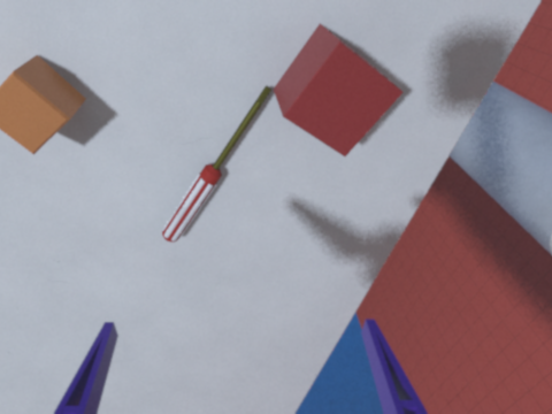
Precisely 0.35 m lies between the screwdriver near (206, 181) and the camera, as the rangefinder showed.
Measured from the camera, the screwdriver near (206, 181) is 0.35 m away.
